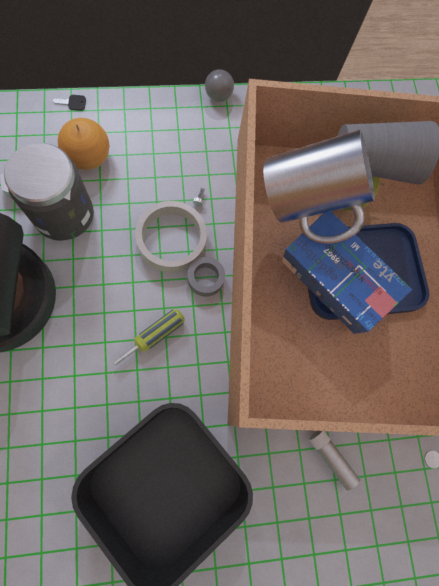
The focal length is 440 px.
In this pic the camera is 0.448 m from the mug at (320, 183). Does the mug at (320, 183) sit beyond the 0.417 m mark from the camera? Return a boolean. true
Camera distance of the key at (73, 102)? That's 0.631 m.
